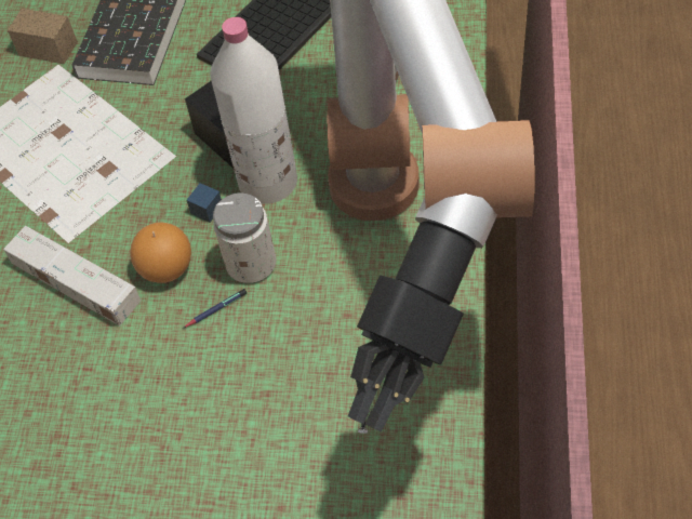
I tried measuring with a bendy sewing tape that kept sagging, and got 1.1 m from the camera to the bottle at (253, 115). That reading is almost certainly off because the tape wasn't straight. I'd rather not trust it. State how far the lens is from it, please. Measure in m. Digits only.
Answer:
1.41
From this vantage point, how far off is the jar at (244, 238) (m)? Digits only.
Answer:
1.41
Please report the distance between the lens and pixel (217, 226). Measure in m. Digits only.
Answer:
1.41
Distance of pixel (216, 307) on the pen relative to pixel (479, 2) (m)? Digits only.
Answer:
0.68
